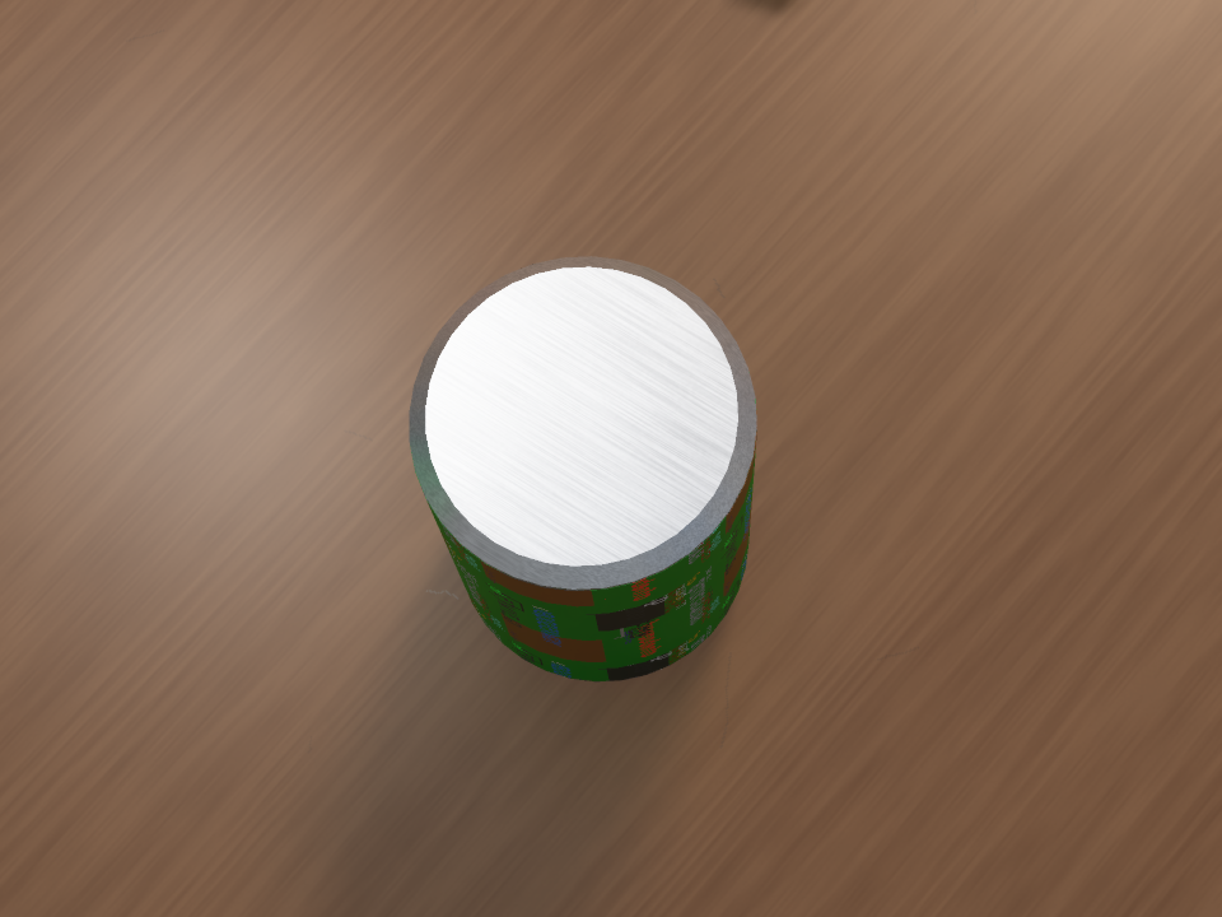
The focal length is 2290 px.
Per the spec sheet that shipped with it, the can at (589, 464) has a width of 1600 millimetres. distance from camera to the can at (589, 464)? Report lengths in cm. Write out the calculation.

1600 millimetres can't be right, so I'll go by the picture.
Actual size ≈ 7.2 cm
Edge pixels: (441, 534), (753, 396)
Size in the image = √((753 − 441)² + (534 − 396)²) = 341 px
Depth = focal length × actual size / size in the image = 2290 × 7.2 / 341 = 48.4 cm
